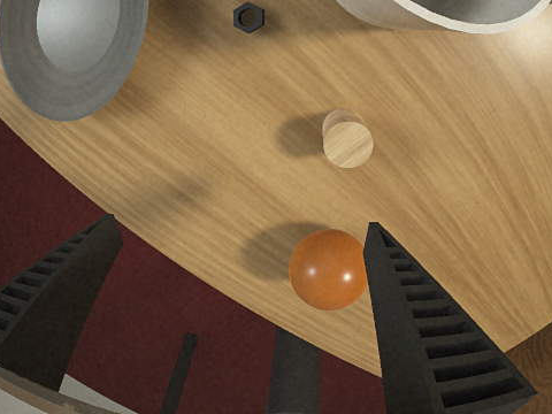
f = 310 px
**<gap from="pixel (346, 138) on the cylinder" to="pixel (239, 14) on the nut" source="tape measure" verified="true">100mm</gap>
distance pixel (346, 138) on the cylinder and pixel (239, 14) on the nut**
100mm

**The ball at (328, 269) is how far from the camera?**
198mm

